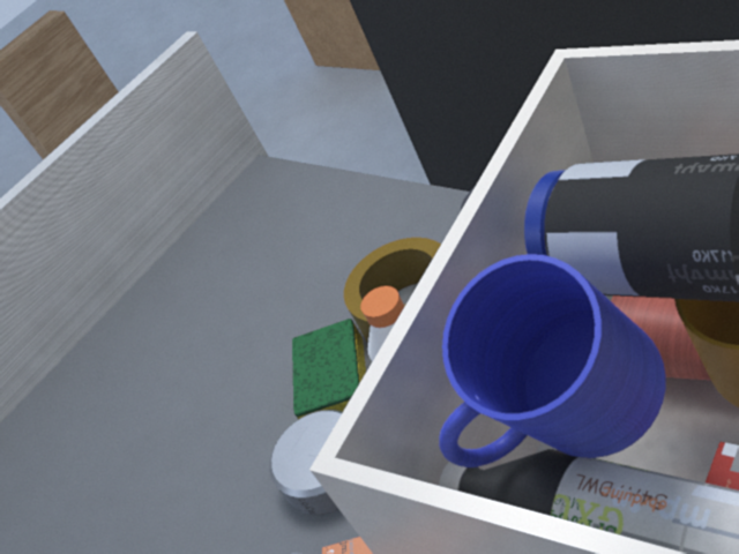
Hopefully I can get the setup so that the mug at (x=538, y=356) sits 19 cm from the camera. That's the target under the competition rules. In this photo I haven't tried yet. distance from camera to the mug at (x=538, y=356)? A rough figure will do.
54 cm
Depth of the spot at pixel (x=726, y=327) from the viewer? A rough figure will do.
63 cm
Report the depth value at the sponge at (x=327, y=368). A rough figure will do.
81 cm
